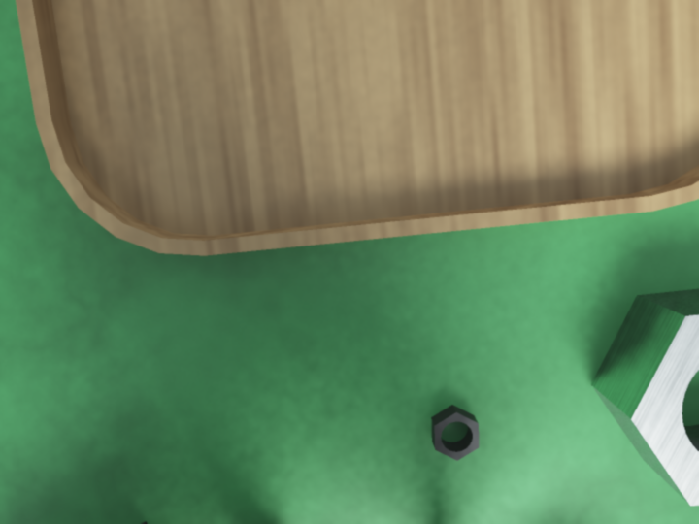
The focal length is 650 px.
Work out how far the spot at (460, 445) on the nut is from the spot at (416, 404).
0.5 inches

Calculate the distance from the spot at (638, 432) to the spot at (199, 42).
4.6 inches

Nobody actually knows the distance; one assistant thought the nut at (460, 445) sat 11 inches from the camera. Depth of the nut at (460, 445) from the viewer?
5.7 inches

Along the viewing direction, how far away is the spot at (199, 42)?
5.1 inches

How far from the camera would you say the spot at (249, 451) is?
5.8 inches

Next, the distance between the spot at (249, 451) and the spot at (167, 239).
2.1 inches

